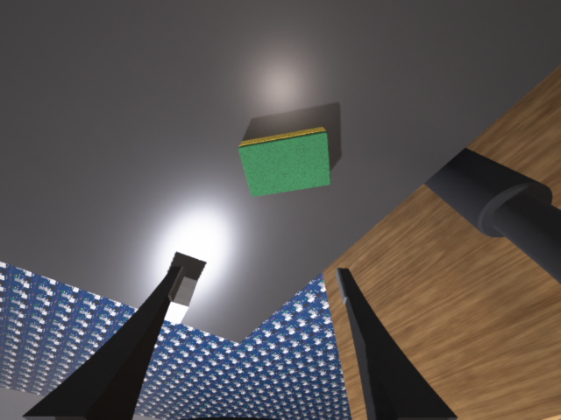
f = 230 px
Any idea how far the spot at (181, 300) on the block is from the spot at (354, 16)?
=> 42.7 cm.
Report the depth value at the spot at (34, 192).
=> 31.6 cm.
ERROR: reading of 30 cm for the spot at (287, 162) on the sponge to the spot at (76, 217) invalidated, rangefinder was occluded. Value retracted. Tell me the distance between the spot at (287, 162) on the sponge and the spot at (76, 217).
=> 31.8 cm.
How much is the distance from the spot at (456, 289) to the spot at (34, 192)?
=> 78.7 cm.
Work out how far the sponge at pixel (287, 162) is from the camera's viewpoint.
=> 26.9 cm.
